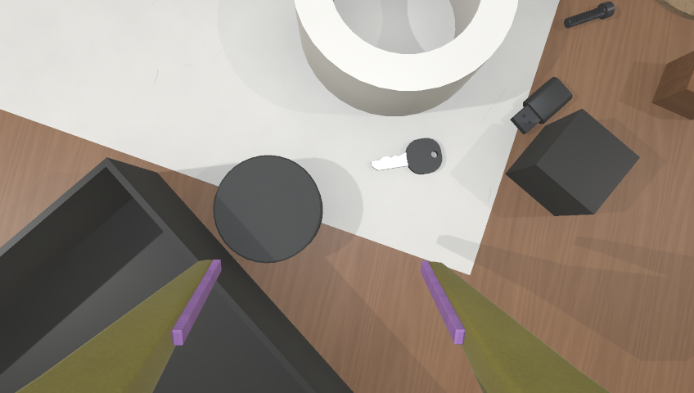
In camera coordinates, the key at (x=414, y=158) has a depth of 247mm.
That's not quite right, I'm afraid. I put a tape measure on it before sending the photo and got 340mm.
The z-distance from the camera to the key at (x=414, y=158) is 340mm.
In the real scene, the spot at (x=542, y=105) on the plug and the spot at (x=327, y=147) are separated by 175mm, point to point.
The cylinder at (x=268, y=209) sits 303mm from the camera.
